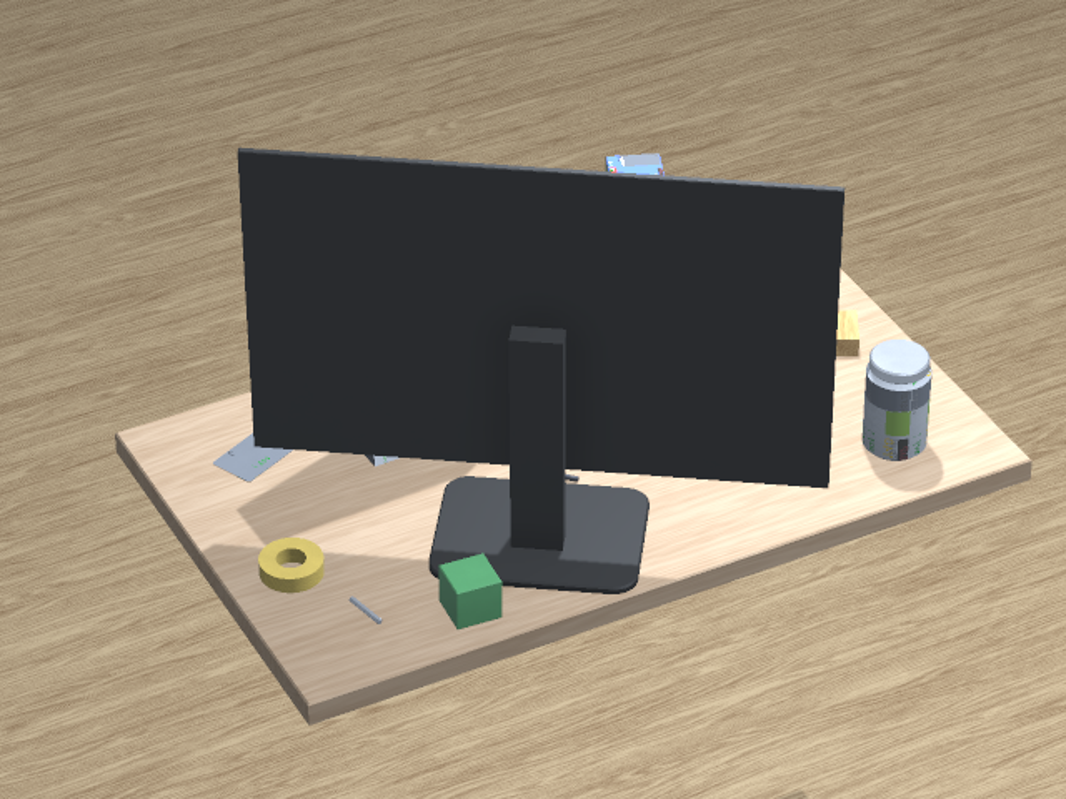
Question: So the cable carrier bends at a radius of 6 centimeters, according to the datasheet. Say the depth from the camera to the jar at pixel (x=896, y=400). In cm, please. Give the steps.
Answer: True size ≈ 6.7 cm
Edges: (866, 398), (929, 402)
Size in pixels = √((929 − 866)² + (402 − 398)²) = 63 px
Focal length ≈ 4020 px
Depth = focal length × true size ÷ size in pixels = 4020 × 6.7 ÷ 63 = 427.5 cm
